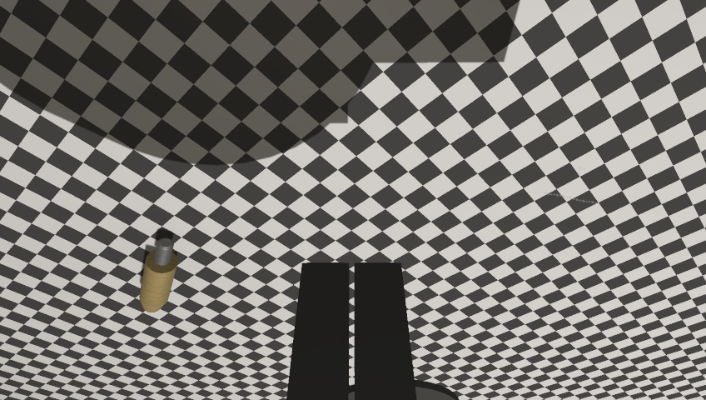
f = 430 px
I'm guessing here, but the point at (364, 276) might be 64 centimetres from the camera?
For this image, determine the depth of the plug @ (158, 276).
~15.6 centimetres
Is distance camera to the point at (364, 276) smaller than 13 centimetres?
yes
